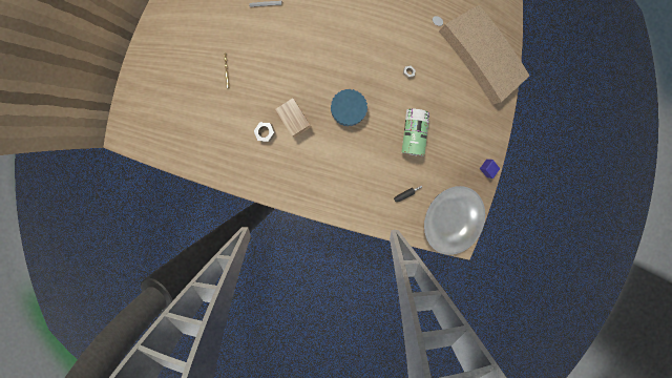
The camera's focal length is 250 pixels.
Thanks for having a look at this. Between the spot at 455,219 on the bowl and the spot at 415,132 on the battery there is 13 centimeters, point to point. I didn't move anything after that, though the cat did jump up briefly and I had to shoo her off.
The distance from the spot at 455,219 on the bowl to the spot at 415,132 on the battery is 13 centimeters.
